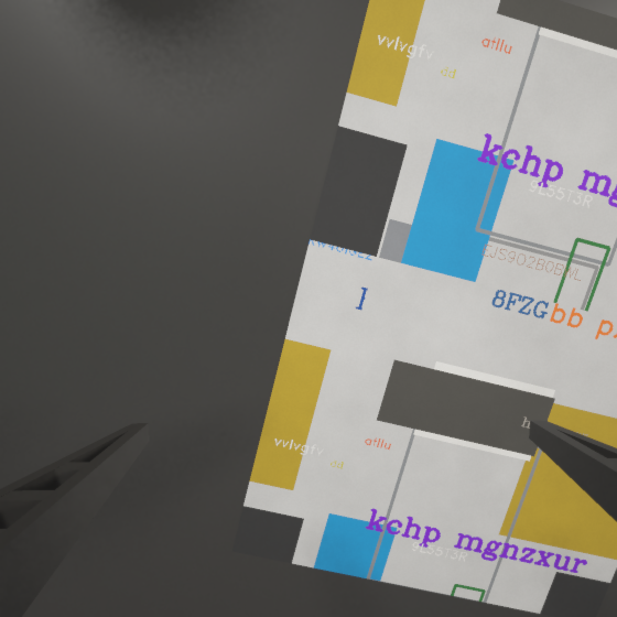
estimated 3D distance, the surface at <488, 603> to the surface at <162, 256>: 26 cm
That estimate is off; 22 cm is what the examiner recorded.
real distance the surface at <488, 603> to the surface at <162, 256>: 22 cm
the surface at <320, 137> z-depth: 15 cm
